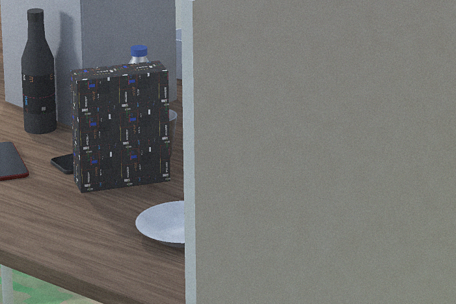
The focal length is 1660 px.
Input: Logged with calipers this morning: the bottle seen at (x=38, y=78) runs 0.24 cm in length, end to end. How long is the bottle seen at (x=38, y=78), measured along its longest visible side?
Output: About 0.24 meters, going by the photo. Is 0.24 cm a typo?
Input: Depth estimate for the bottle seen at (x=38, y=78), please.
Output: 3.04 meters
